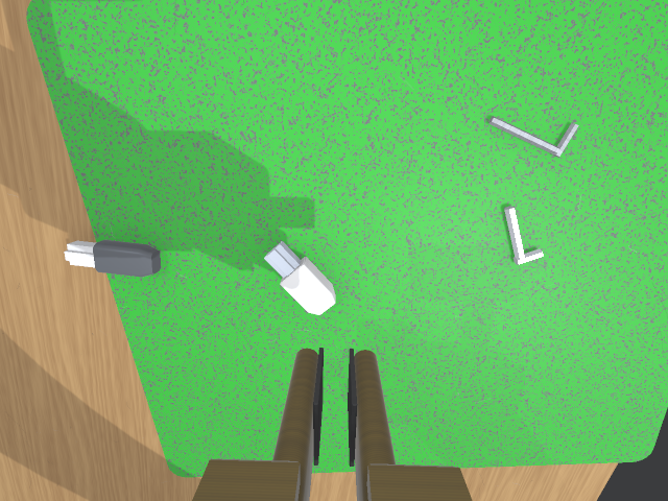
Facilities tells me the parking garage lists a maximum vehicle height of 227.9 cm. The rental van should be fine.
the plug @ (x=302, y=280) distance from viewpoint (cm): 15.7
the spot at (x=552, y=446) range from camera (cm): 20.8
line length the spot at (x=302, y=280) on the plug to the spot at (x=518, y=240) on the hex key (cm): 11.4
